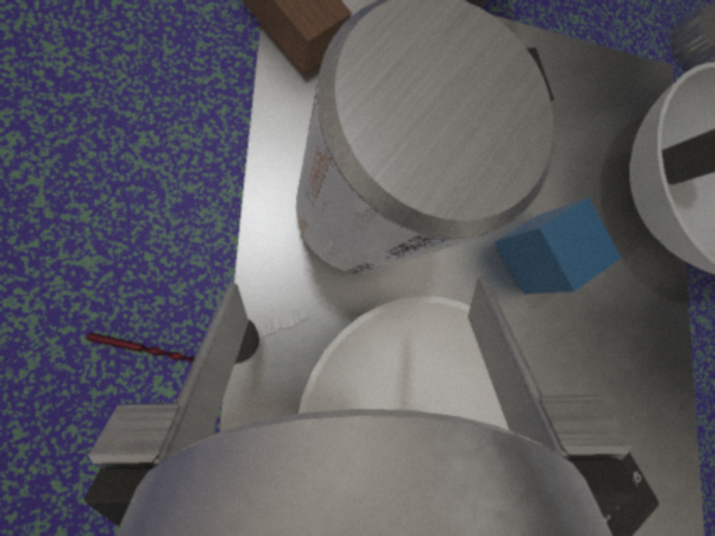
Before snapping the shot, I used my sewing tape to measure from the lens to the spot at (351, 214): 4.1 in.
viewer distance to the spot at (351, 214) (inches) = 4.1
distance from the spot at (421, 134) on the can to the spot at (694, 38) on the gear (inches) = 13.1
